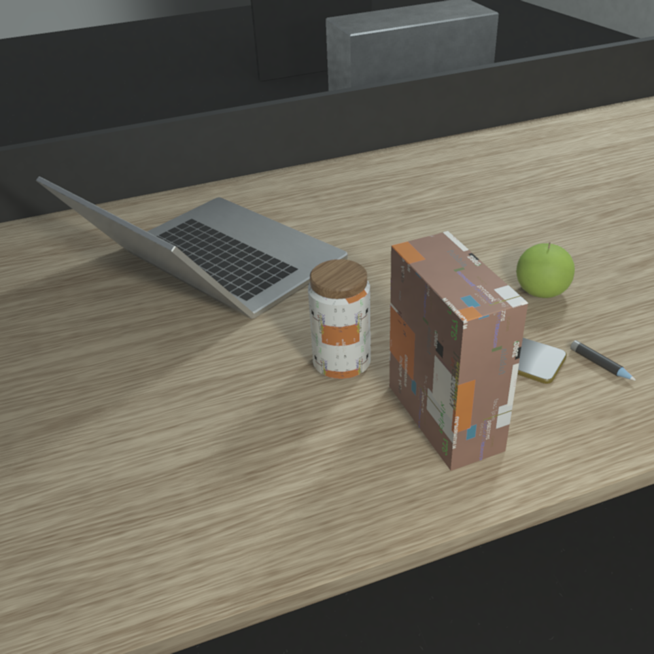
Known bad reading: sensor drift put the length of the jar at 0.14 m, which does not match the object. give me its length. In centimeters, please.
15.4 centimetres
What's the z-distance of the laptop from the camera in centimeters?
121.7 centimetres
